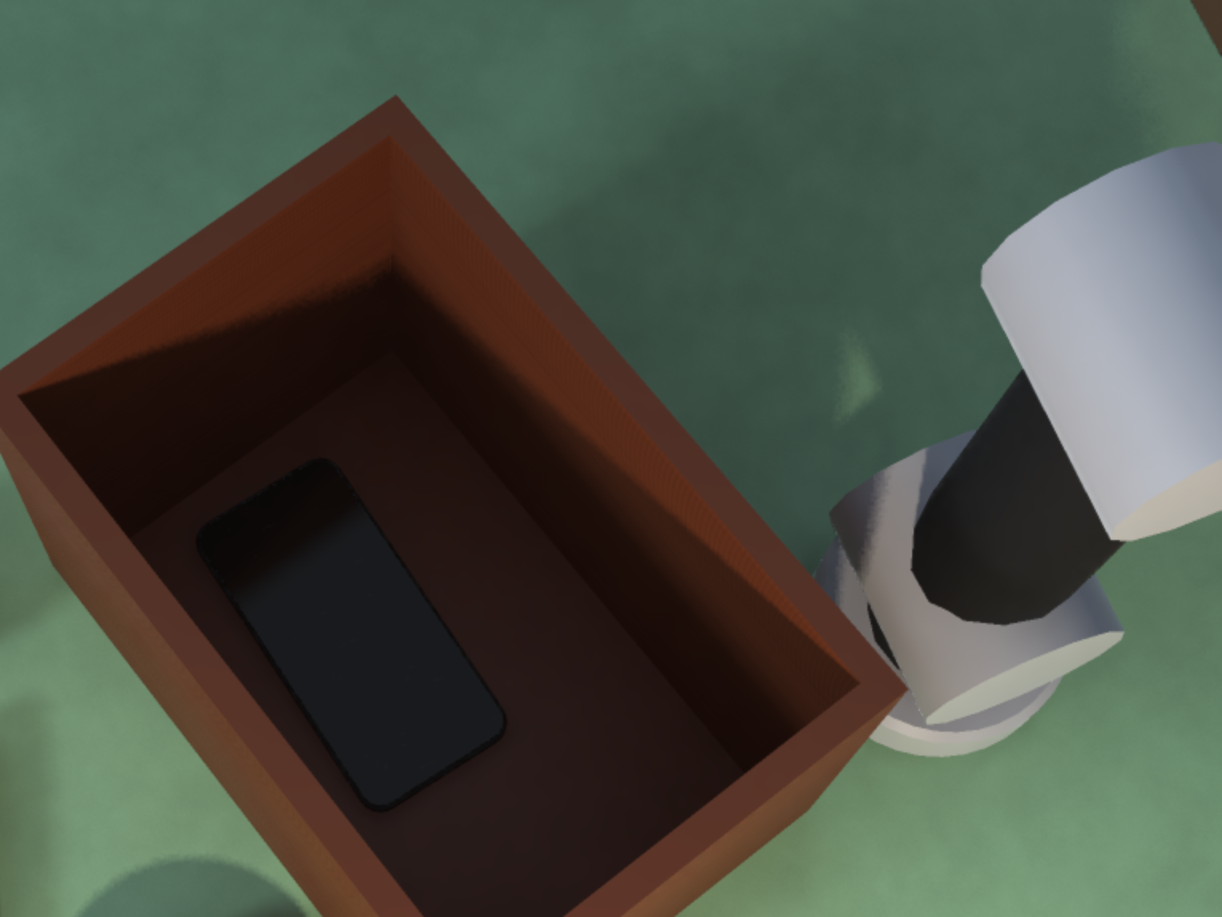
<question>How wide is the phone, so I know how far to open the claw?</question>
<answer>7.5 cm</answer>
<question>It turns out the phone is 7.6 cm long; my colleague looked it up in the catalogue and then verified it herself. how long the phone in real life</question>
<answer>7.6 cm</answer>
